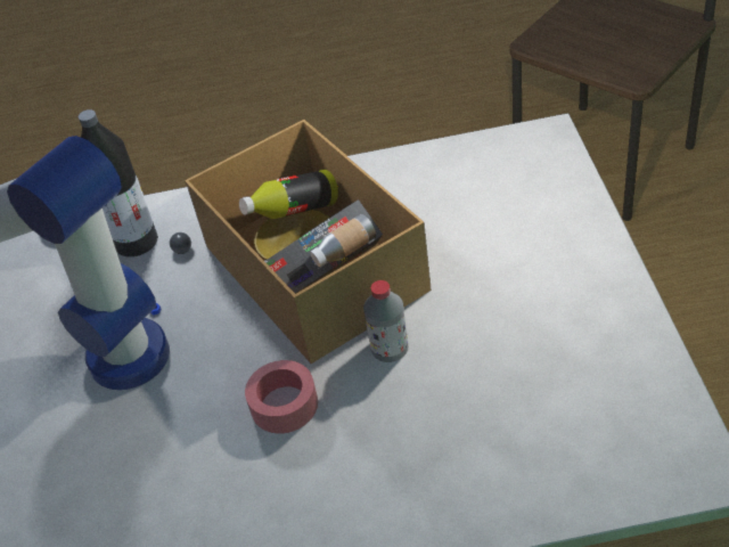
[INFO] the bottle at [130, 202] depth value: 188 cm
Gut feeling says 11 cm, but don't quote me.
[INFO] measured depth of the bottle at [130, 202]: 188 cm
